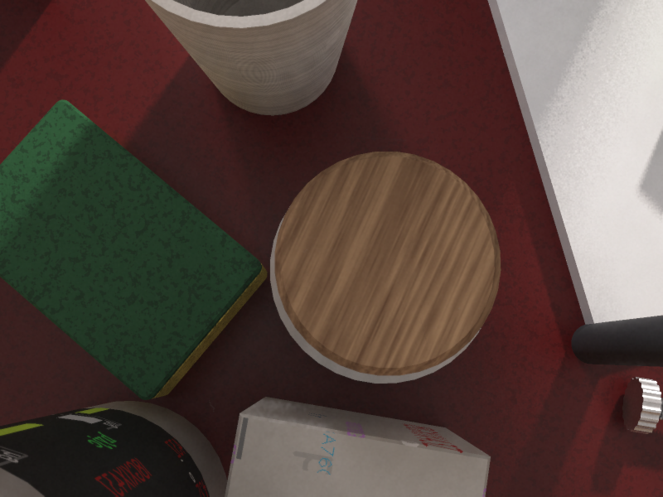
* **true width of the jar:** 5.8 centimetres
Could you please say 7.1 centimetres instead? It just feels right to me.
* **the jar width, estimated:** 5.8 centimetres
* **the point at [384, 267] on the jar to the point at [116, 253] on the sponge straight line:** 10.8 centimetres
